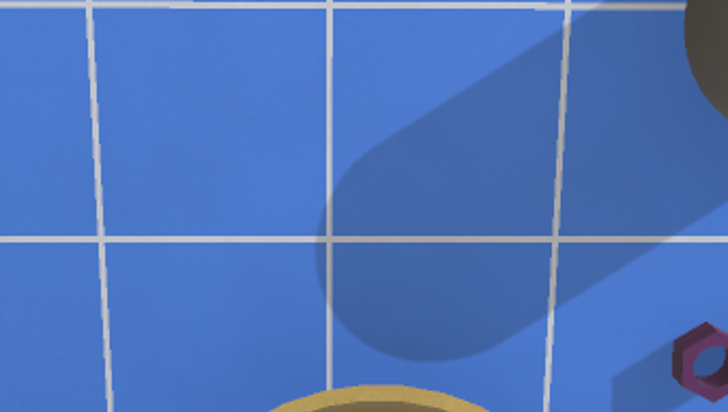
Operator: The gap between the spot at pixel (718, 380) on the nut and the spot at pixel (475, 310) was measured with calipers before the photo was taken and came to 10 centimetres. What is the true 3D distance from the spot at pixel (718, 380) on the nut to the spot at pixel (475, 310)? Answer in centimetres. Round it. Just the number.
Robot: 10
